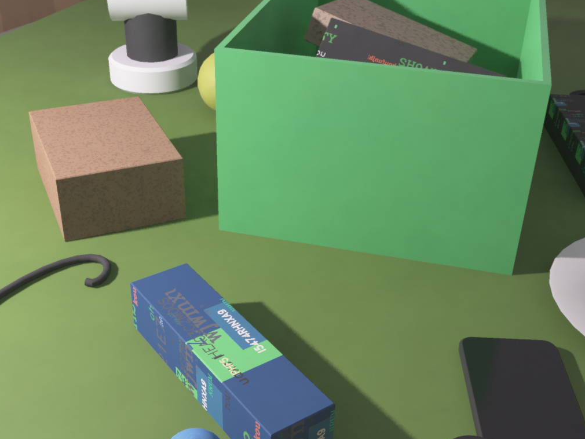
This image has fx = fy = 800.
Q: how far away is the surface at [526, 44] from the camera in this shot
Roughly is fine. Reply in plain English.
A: Somewhere near 88 centimeters.
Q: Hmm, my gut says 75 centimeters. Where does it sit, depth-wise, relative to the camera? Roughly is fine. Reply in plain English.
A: Approximately 88 centimeters.
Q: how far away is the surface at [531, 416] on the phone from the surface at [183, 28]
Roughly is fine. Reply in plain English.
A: The distance is about 88 centimeters.
